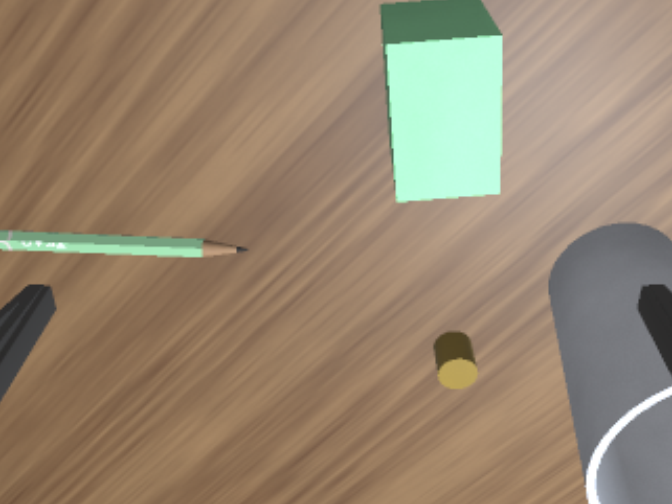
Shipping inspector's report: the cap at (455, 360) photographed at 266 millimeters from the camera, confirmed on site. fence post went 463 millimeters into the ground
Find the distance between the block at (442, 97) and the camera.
The depth is 188 millimeters.
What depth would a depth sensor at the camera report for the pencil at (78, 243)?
That's 251 millimeters.
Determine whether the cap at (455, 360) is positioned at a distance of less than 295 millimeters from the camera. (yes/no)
yes
